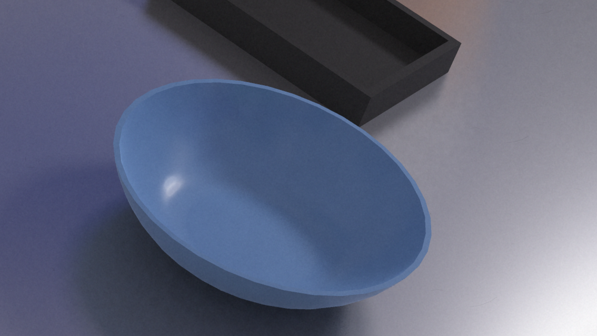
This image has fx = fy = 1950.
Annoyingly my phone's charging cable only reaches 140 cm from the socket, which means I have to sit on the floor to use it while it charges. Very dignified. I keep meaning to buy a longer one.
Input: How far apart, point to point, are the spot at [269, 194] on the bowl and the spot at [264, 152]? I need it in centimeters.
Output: 2.3 cm
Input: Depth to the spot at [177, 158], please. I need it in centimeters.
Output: 97.3 cm
